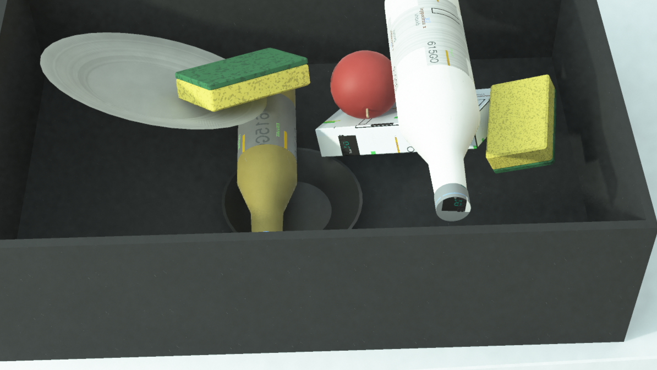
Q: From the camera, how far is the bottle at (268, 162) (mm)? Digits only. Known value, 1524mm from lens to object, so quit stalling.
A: 1524
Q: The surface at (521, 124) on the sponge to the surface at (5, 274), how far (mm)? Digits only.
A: 636
